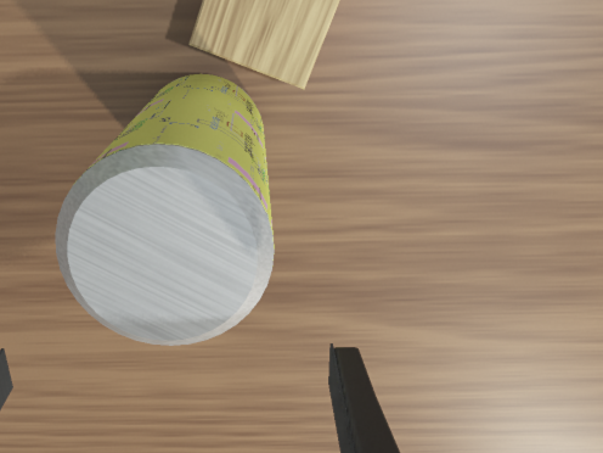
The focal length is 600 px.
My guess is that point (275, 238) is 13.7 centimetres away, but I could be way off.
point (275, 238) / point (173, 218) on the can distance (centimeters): 15
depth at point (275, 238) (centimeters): 28.4
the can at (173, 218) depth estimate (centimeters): 13.6
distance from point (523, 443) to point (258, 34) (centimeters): 26.3
